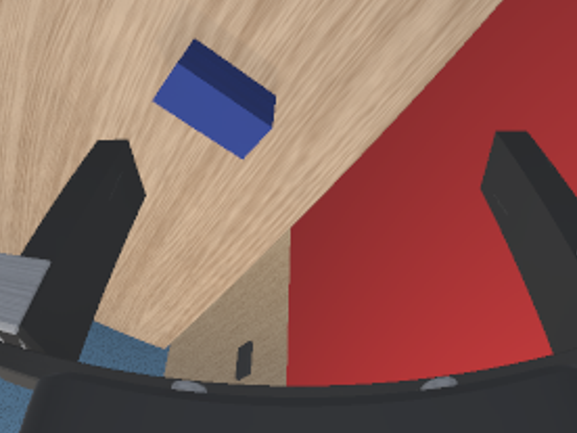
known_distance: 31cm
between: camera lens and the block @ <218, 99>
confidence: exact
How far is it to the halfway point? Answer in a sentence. That would be 15.5cm.
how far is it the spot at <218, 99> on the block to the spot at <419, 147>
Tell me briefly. Straight line: 65.4cm.
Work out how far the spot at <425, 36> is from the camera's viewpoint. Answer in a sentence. The camera is 31.8cm from the spot at <425, 36>.
